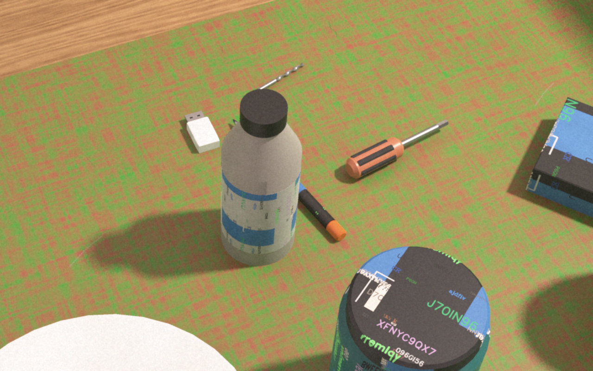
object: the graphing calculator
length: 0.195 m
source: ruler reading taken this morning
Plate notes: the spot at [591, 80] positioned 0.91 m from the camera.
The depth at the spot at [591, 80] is 0.91 m.
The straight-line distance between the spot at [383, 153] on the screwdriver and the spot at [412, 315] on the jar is 0.232 m.
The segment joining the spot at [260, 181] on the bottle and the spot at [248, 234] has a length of 0.062 m.
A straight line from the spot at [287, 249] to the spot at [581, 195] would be 0.224 m long.
